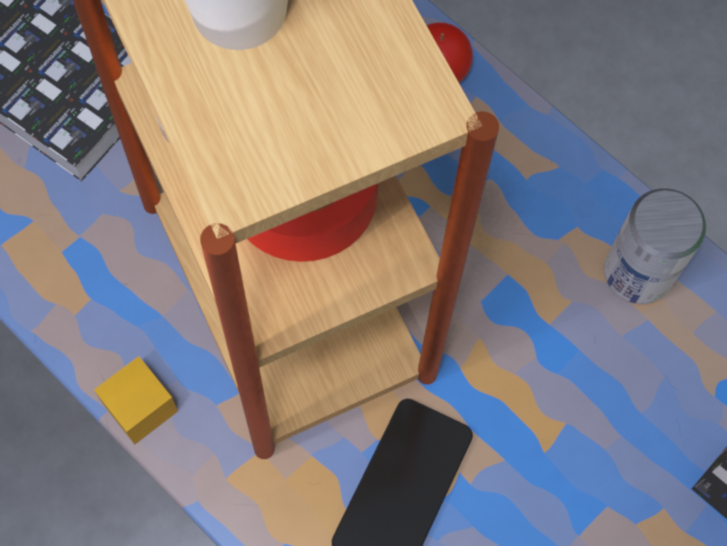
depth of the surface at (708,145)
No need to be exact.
230 cm
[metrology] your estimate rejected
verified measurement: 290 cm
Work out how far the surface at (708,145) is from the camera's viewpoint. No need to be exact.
290 cm
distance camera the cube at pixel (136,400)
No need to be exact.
143 cm
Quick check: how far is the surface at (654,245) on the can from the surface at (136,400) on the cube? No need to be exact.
58 cm
